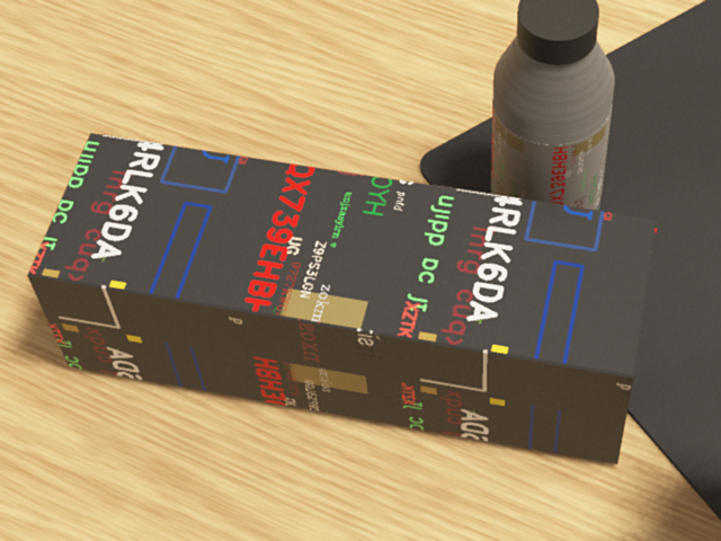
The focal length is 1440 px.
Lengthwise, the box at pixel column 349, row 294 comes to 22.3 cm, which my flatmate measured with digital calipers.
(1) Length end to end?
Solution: 22.3 cm
